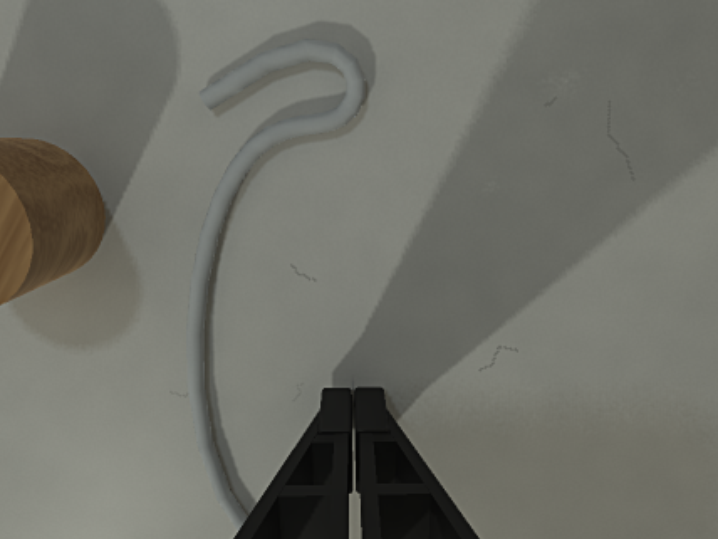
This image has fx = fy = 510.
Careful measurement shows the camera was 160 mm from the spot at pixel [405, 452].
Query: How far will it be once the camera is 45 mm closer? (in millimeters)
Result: 115 mm.
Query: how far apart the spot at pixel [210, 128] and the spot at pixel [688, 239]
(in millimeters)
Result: 179 mm.
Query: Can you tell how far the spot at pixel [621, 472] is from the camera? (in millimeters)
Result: 215 mm.
